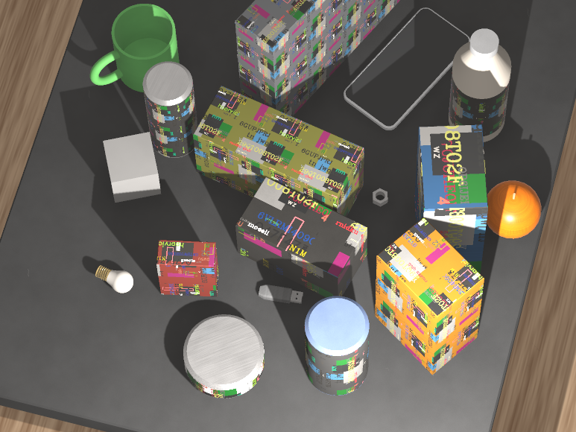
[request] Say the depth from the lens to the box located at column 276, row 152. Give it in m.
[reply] 2.8 m
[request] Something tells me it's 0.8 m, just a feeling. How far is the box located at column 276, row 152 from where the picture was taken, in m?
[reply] 2.8 m
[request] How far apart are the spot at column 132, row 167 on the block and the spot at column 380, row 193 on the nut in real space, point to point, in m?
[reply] 0.3 m
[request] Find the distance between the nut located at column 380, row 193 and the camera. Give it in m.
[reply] 2.9 m
